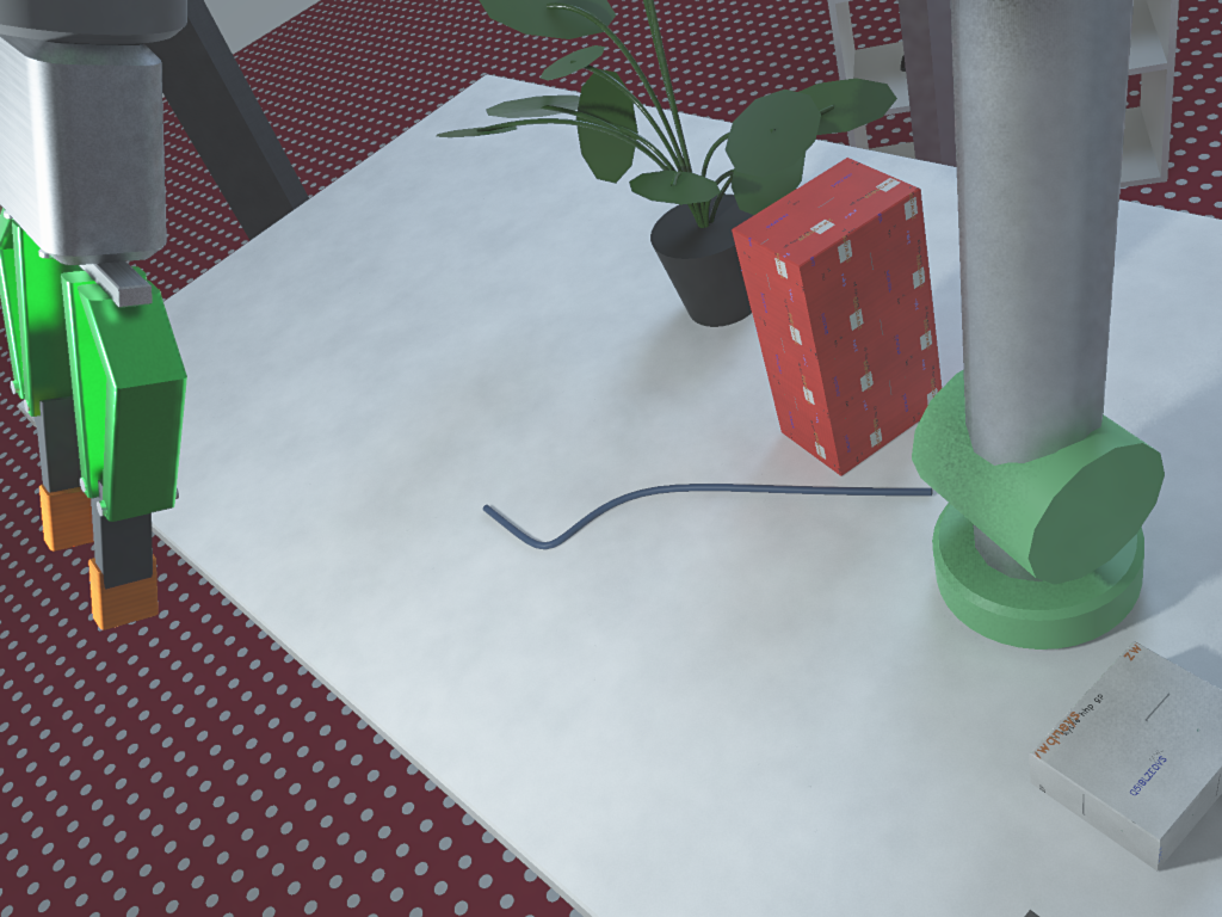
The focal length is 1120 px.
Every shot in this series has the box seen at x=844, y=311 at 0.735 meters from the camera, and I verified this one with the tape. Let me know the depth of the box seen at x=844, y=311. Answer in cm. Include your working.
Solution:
Distance from the camera ≈ 73.5 cm (your figure)
So the depth is 73.5 cm.
